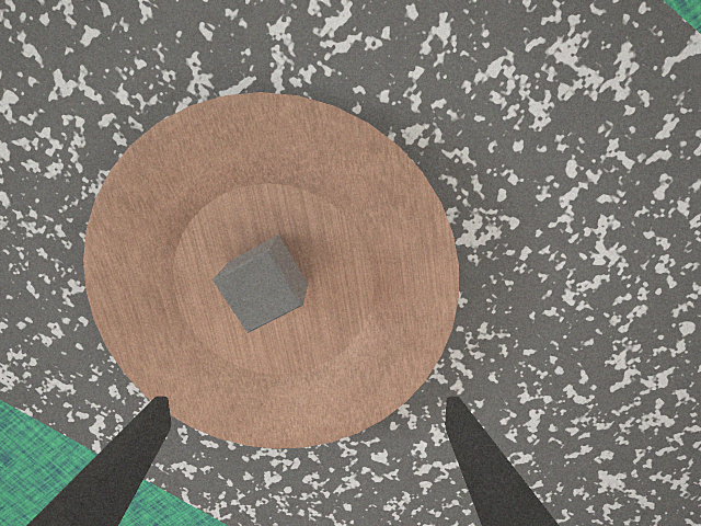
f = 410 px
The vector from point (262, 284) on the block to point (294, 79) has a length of 9.8 cm.
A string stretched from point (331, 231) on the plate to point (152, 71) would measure 11.5 cm.
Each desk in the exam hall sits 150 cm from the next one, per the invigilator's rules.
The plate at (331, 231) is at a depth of 21.2 cm.
